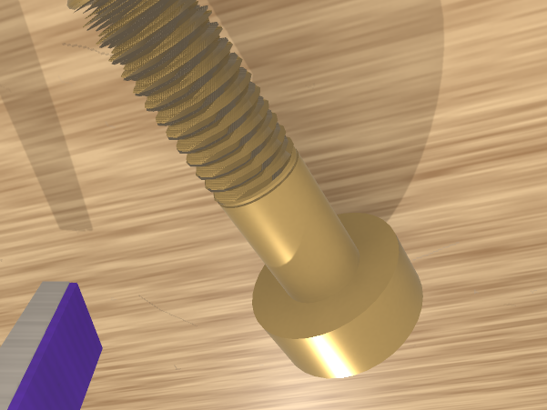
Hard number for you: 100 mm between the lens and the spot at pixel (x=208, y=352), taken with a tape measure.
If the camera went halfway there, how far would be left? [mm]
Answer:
50
